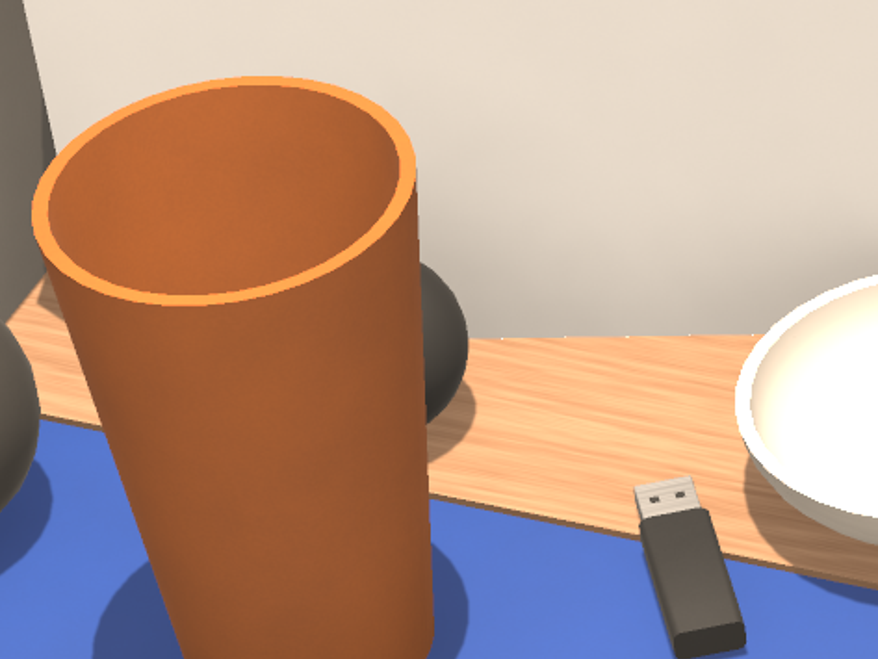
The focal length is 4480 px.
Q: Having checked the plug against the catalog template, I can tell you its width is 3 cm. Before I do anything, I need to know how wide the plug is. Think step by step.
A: Actual span ~ 3.0 cm (from the question)
There's nothing to calculate: the width is 3.0 cm.
